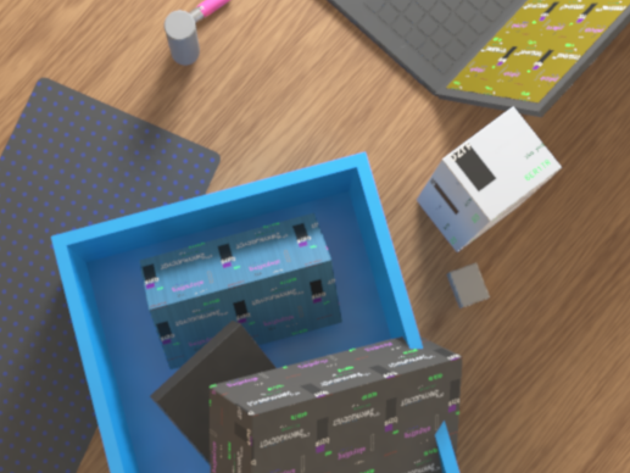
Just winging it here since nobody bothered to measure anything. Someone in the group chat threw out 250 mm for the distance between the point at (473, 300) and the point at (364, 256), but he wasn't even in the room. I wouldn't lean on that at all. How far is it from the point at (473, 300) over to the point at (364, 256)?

117 mm.

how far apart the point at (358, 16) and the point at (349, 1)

19 mm.

